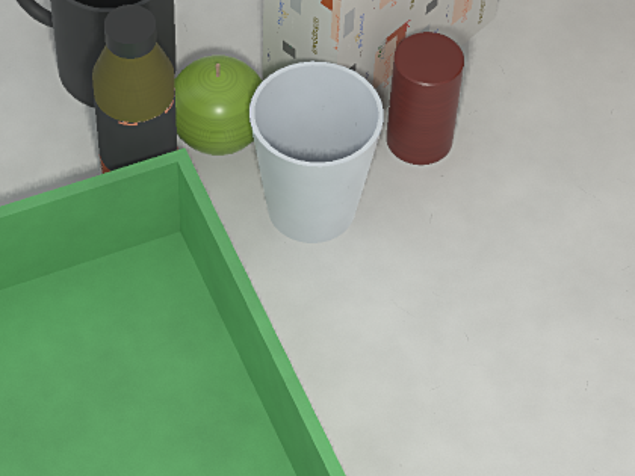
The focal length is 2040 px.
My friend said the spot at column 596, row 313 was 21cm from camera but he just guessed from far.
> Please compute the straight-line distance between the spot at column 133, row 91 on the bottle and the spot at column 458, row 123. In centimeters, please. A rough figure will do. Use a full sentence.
Between the spot at column 133, row 91 on the bottle and the spot at column 458, row 123, the distance is 24cm.
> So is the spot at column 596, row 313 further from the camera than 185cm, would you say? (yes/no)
no
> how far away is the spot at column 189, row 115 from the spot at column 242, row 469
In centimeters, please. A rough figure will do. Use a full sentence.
Measured point to point, the spot at column 242, row 469 and the spot at column 189, row 115 are 23cm apart.
